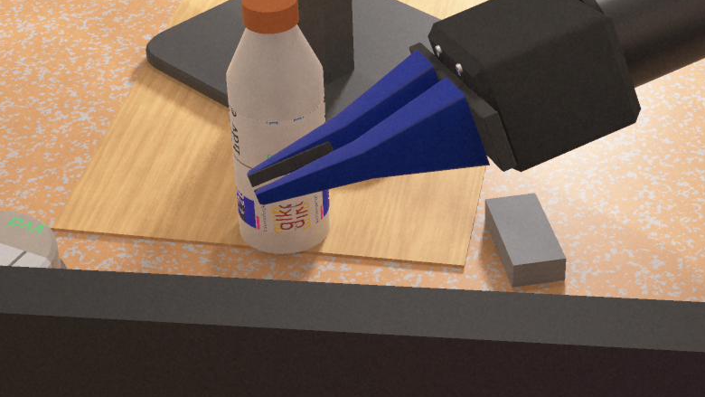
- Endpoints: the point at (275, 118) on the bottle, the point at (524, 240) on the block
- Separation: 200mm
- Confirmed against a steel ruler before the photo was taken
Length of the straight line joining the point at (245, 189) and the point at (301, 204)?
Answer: 42mm
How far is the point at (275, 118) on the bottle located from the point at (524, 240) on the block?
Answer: According to the information above, 200mm.
